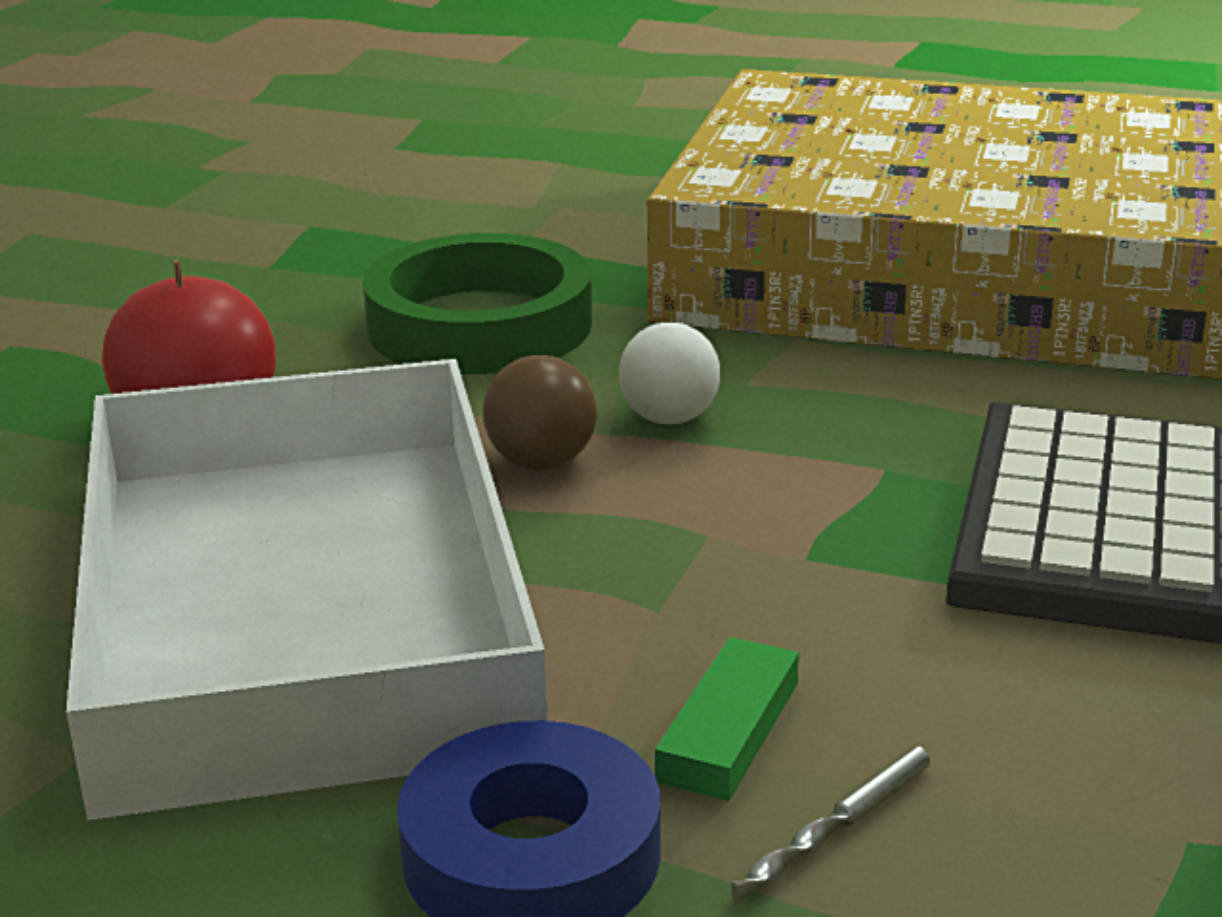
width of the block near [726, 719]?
25mm
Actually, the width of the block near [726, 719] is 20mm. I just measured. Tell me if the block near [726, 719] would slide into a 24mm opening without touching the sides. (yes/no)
yes
